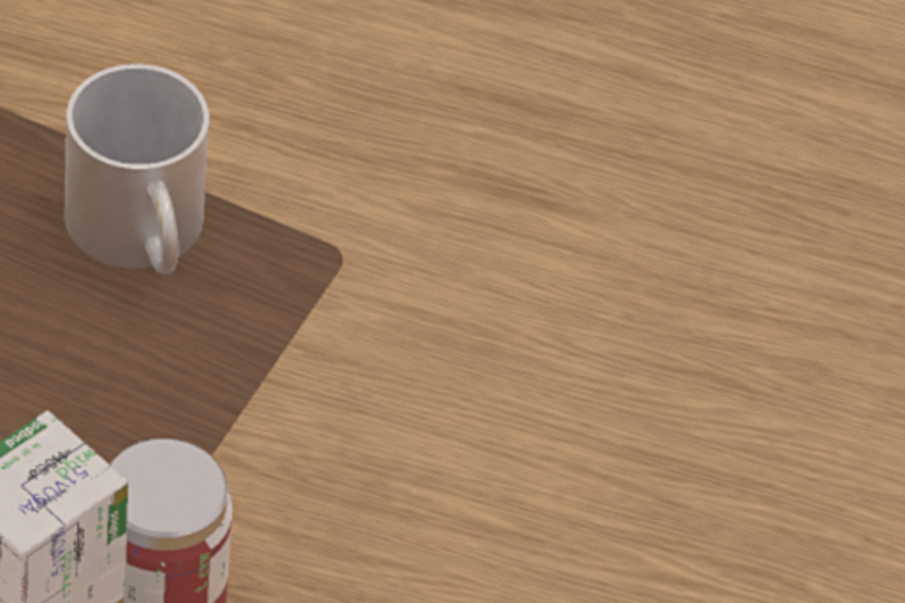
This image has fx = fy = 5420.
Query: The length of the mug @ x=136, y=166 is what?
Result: 12 centimetres
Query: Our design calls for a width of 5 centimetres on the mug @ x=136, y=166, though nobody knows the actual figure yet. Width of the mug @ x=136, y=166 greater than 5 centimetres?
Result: yes
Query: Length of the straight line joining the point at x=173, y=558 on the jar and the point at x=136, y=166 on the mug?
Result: 30 centimetres
